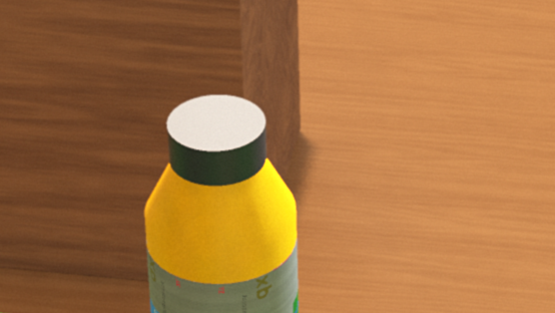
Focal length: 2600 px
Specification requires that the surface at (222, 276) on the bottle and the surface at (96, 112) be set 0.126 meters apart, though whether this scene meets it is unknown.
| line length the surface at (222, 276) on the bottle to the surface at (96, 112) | 1.475 meters |
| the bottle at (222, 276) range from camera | 0.797 meters |
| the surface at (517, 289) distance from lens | 2.344 meters |
